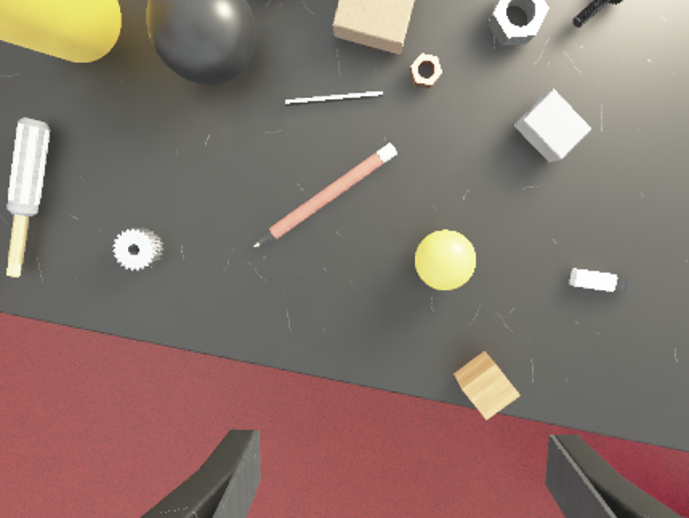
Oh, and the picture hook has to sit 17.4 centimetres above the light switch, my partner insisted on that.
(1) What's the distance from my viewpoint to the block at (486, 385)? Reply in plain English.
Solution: Along the camera's viewing axis, the block at (486, 385) is 32.3 centimetres out.
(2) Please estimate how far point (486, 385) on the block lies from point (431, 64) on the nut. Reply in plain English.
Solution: Measured point to point, point (486, 385) on the block and point (431, 64) on the nut are 23.3 centimetres apart.
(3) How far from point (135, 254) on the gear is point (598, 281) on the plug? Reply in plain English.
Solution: The 3D distance between point (598, 281) on the plug and point (135, 254) on the gear comes to 34.6 centimetres.
